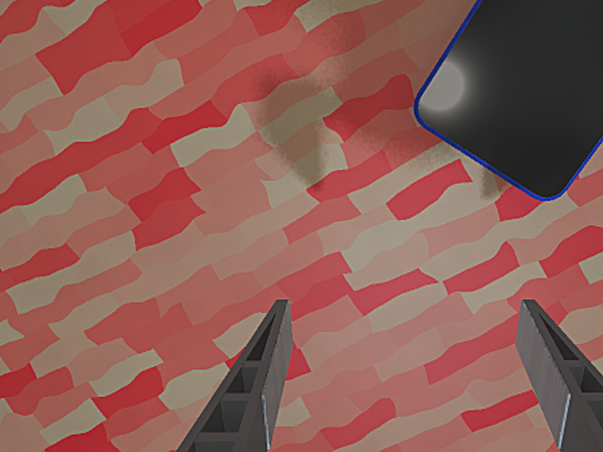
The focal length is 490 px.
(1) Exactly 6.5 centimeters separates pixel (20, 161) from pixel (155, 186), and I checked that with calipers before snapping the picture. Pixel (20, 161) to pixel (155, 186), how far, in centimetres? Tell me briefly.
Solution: Measured in 3D, the distance from pixel (20, 161) to pixel (155, 186) is 6.5 cm.
